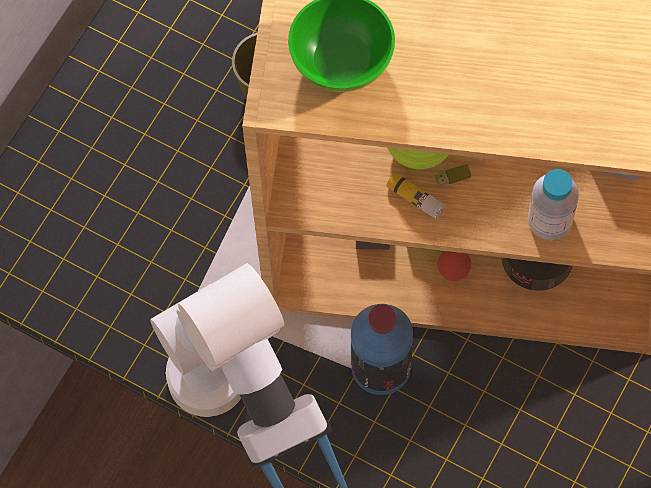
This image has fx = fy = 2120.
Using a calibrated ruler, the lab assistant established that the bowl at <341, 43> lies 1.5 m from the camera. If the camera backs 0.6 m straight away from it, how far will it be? 2.1 m.
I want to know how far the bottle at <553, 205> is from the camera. 1.58 m.
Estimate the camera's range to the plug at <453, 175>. 1.65 m.
